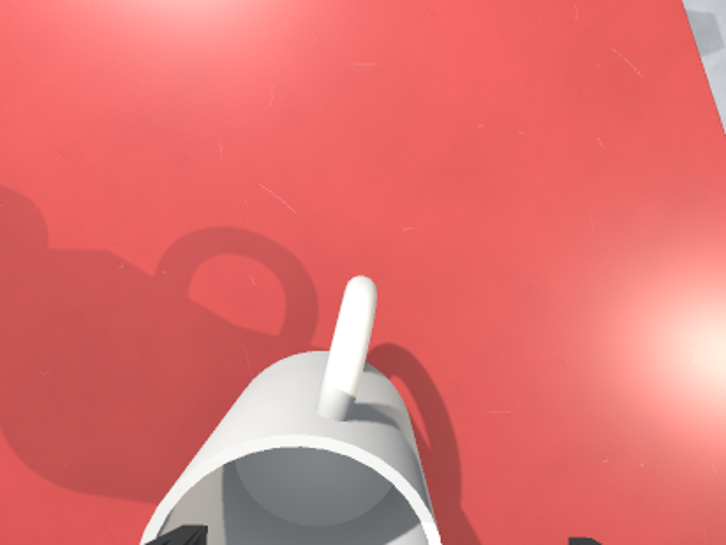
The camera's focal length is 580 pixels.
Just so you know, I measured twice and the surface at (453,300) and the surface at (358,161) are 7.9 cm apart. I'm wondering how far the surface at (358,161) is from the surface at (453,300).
7.9 cm.
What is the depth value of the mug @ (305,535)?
26.6 cm.
